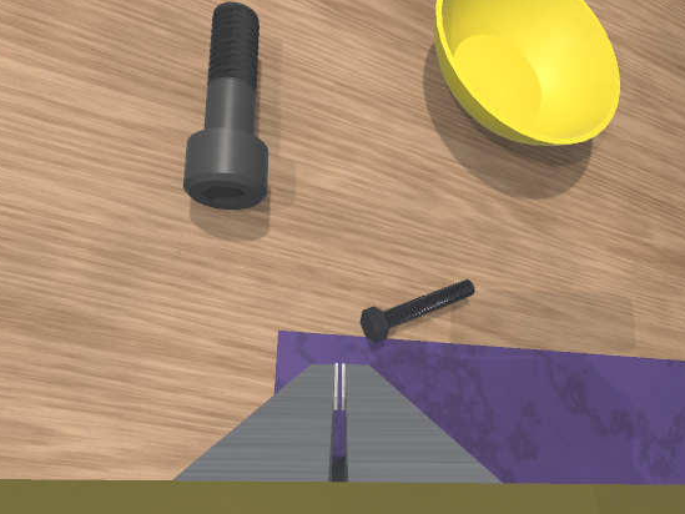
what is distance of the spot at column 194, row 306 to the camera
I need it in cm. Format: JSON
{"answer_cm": 18.5}
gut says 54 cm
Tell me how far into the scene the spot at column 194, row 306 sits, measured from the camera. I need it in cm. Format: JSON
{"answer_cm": 18.5}
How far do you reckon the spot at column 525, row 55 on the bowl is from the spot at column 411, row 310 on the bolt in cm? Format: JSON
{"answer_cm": 17.5}
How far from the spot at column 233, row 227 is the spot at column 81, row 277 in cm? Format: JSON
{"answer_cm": 5.8}
